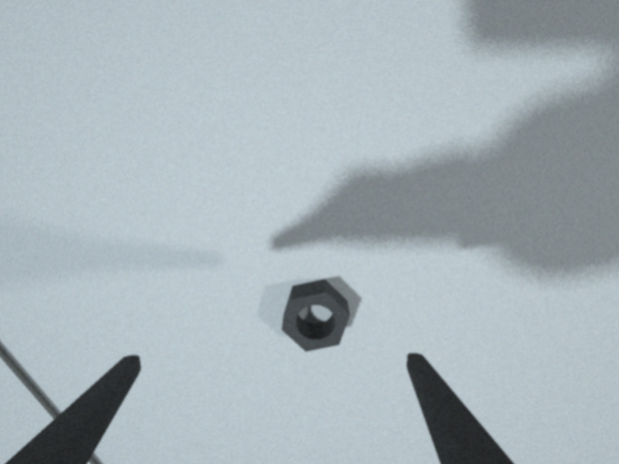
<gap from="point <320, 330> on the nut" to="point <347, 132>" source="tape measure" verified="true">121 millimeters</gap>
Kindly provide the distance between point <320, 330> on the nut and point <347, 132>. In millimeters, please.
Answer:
No need to estimate: it's 121 millimeters.
